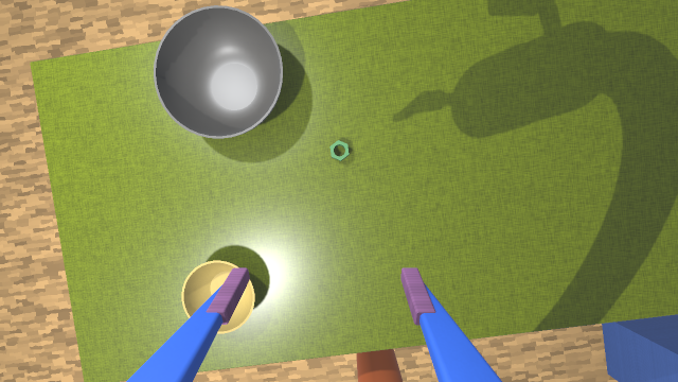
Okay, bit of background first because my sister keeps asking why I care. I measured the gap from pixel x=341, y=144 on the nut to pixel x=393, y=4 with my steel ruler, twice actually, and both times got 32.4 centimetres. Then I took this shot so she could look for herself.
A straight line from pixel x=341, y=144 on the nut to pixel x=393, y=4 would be 32.4 centimetres long.
